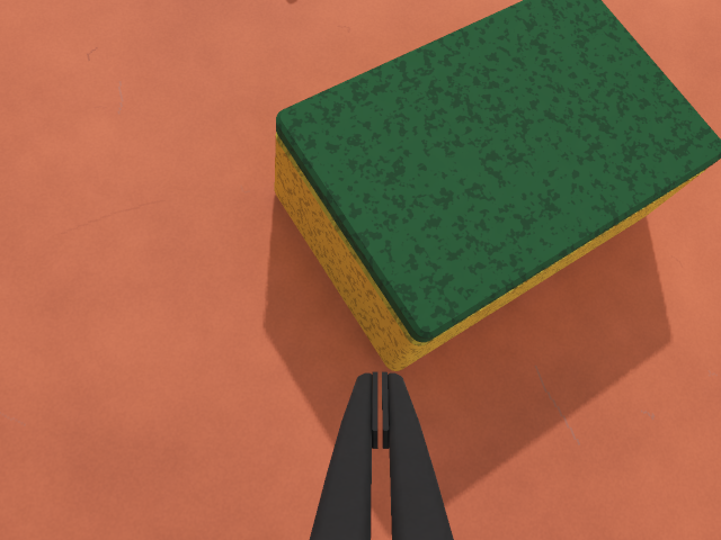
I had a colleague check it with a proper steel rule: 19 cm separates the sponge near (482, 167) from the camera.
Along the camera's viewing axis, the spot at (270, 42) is 25 cm out.
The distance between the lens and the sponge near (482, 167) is 19 cm.
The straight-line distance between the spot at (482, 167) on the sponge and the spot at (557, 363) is 8 cm.
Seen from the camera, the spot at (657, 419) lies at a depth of 22 cm.
